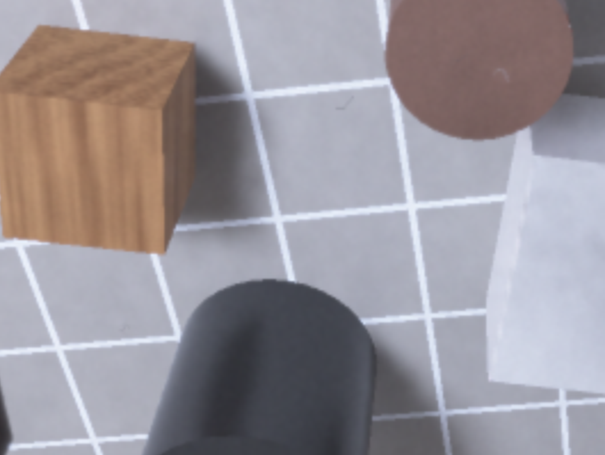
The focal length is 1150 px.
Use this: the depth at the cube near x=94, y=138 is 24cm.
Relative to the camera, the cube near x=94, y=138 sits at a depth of 24cm.
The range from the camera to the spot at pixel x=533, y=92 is 21cm.
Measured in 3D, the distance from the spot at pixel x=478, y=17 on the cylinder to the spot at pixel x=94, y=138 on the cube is 8cm.
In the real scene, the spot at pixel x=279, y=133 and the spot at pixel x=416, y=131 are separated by 3cm, point to point.
